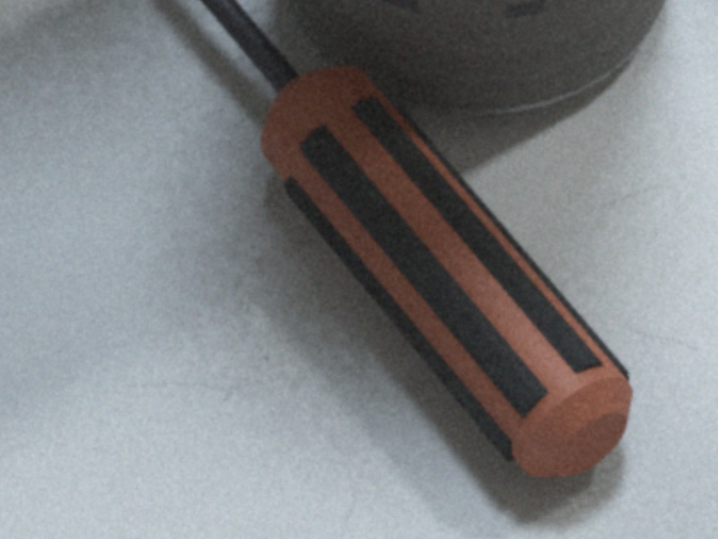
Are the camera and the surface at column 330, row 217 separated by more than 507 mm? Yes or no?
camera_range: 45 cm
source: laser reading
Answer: No
